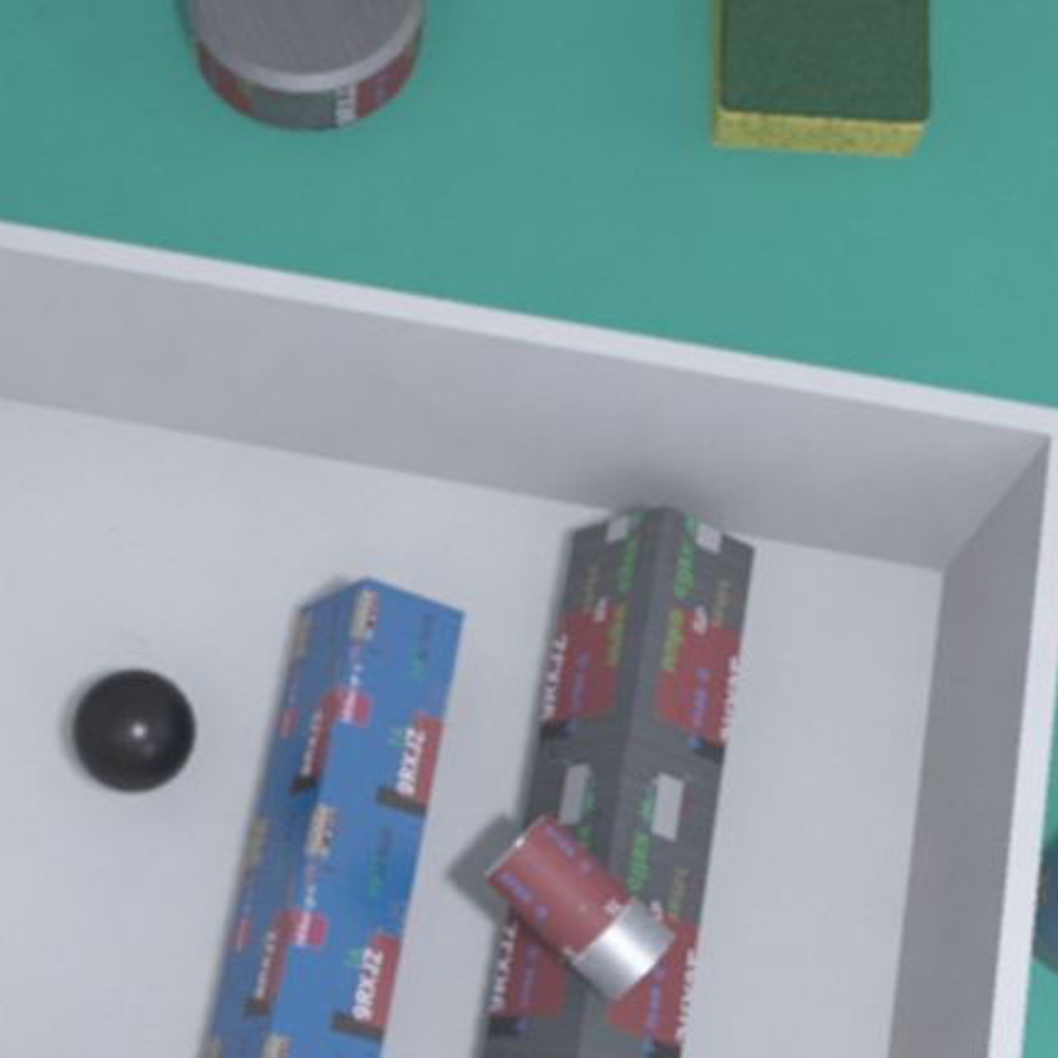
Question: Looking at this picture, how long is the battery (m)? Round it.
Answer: Around 0.05 m.

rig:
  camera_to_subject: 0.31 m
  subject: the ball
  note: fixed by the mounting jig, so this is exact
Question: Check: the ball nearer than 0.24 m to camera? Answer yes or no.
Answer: No.

